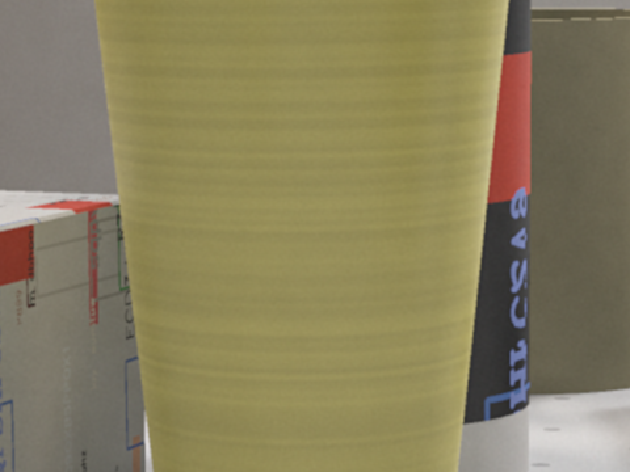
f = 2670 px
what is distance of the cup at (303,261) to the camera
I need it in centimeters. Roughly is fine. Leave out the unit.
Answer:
47
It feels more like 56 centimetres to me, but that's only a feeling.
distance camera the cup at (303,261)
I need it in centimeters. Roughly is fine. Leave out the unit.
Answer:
47
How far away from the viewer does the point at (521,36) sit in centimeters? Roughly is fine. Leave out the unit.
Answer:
58
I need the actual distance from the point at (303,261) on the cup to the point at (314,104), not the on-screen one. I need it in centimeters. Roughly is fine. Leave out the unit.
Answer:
3
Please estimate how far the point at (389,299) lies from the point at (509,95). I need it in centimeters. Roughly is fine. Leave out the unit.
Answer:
11
